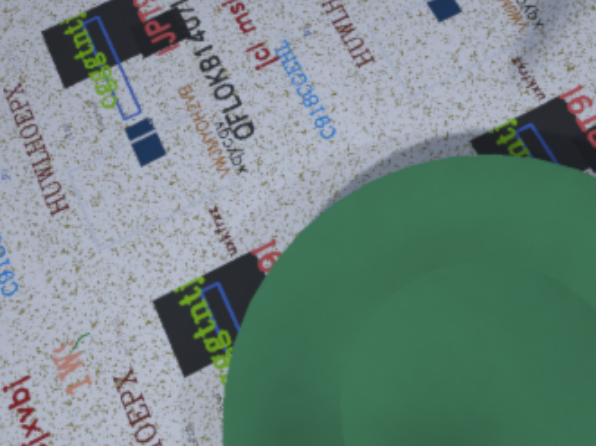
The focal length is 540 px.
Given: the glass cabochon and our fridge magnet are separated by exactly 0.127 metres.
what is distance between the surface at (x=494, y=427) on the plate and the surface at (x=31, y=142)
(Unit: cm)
About 31.3 centimetres.
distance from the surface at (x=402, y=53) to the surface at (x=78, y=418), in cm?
About 27.2 centimetres.
